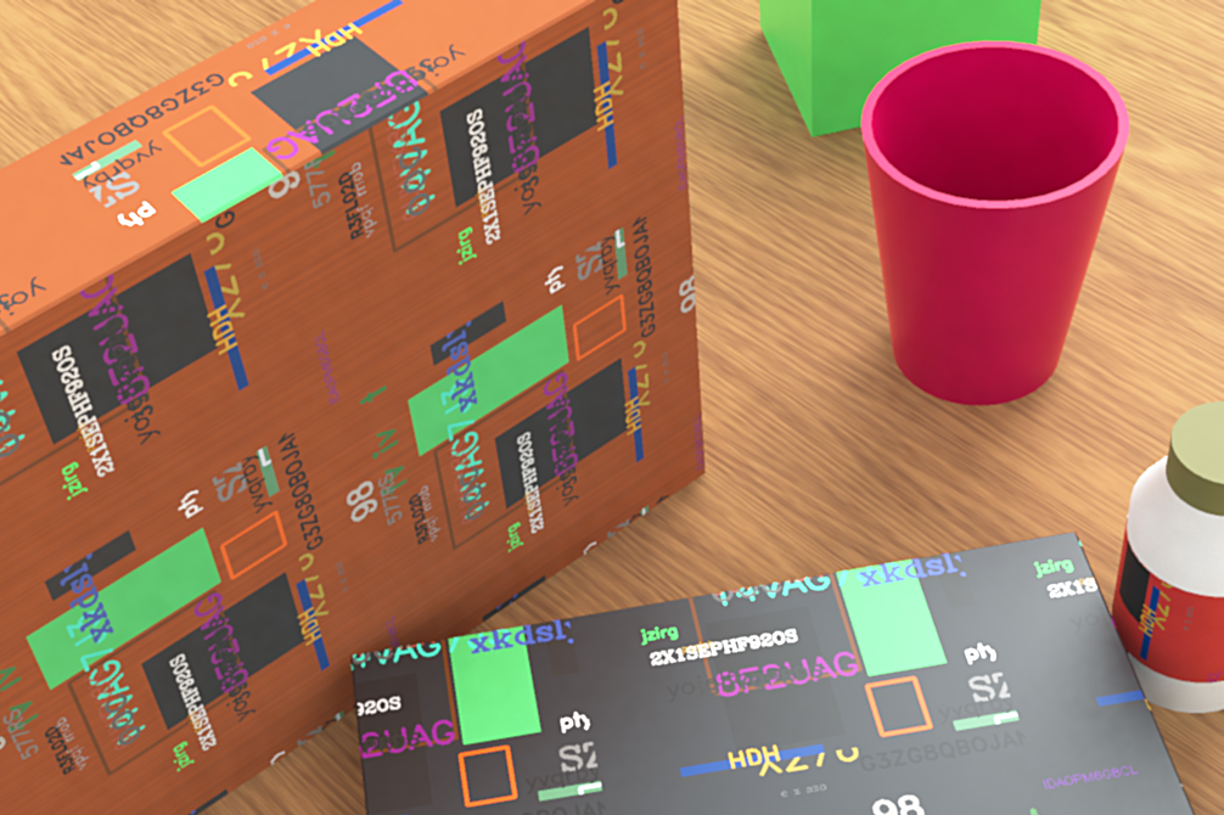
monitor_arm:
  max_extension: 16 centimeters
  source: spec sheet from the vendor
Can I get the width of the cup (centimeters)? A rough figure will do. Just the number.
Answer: 7
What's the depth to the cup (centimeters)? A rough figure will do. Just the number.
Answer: 64
